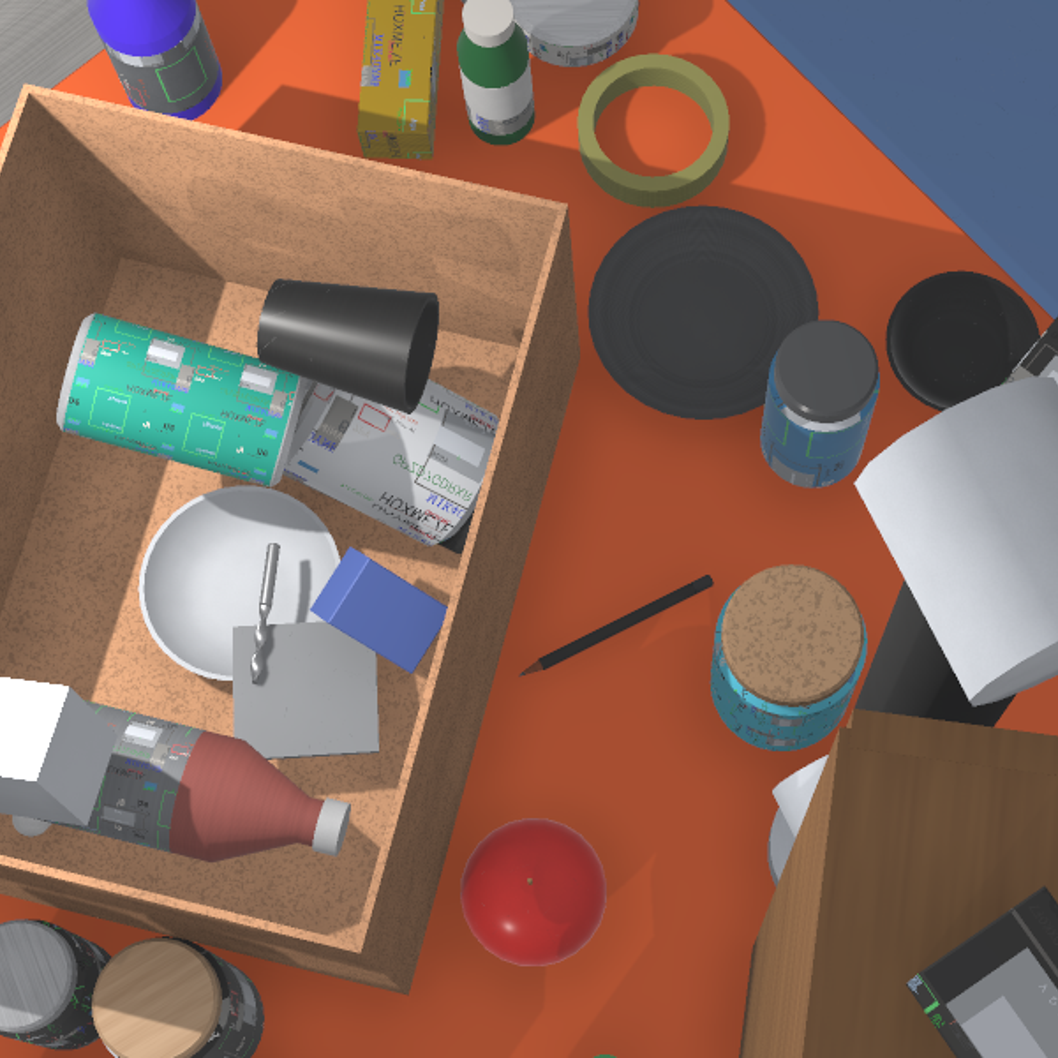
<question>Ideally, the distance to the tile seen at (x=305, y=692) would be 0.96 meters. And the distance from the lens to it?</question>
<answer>1.278 meters</answer>
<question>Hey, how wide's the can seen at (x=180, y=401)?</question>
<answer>0.064 meters</answer>
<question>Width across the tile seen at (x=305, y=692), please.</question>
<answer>0.081 meters</answer>
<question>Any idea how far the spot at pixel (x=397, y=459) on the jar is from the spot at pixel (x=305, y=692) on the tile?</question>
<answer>0.146 meters</answer>
